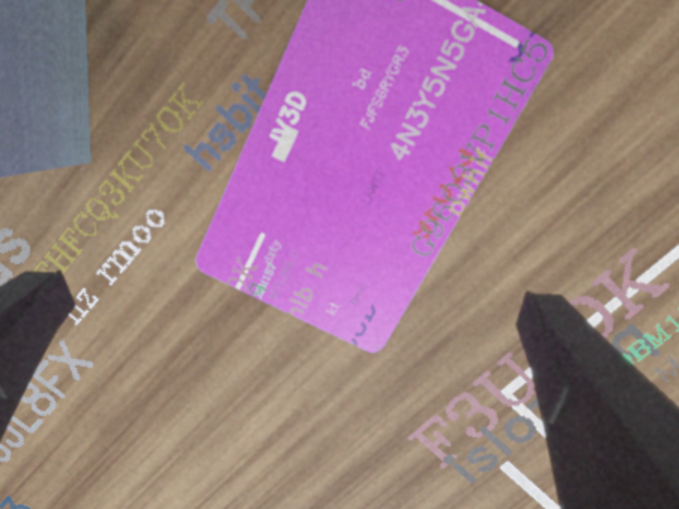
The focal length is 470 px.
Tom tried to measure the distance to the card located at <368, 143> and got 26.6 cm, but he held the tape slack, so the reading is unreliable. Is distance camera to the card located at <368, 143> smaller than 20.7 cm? Yes
